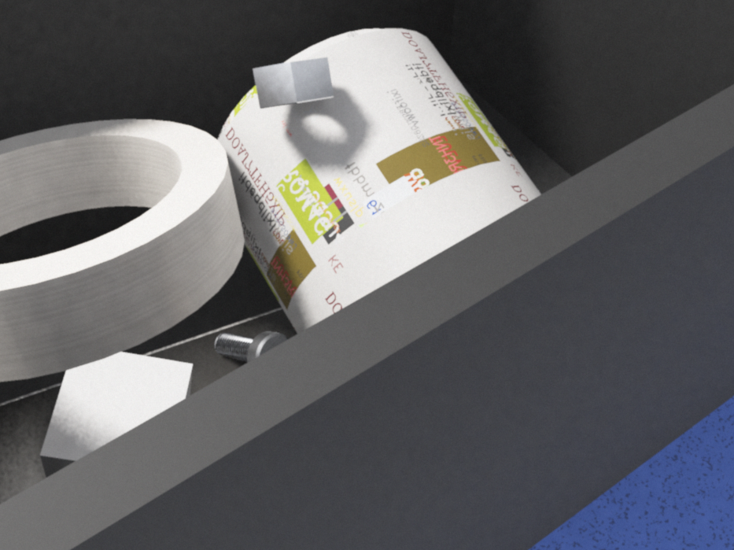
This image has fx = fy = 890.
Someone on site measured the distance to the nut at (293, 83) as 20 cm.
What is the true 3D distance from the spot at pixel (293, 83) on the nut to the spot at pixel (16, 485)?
14.2 cm
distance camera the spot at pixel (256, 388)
10.9 cm
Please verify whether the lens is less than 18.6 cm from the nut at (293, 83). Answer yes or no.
no
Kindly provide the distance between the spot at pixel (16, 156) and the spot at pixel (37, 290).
7.9 cm
